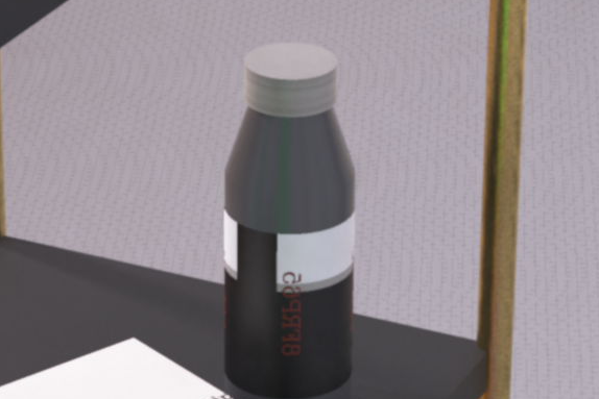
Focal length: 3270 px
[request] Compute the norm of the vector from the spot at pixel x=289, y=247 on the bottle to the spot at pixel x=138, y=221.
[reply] about 2.4 m
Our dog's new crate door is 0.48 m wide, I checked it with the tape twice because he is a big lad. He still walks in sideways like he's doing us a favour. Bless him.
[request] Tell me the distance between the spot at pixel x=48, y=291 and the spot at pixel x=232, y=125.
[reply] about 2.494 m
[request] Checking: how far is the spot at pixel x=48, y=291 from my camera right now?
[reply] about 1.176 m
